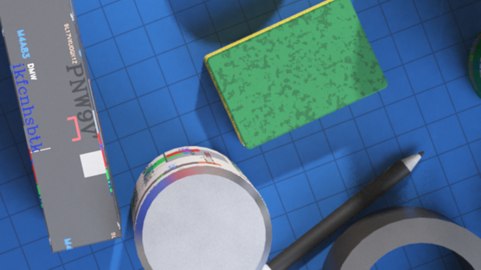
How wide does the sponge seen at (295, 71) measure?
About 61 mm across.

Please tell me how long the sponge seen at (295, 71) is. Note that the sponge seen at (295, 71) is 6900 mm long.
Roughly 94 mm. The 6900 mm figure must have the wrong number or unit.

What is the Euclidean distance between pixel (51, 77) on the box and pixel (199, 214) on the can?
Around 110 mm.

